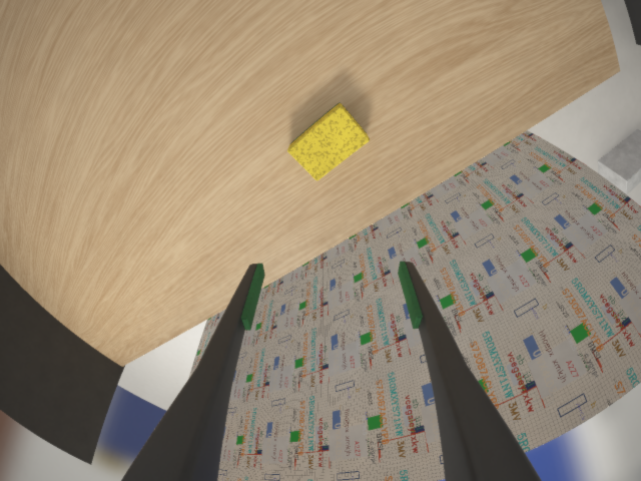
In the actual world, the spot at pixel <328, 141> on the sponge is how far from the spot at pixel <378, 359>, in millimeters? 558 mm
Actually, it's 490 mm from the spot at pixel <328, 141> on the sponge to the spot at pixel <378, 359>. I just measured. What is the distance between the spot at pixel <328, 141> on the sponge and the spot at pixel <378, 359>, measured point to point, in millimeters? 490 mm
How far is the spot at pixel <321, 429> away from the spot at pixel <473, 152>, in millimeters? 626 mm
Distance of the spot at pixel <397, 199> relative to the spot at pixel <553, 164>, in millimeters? 599 mm
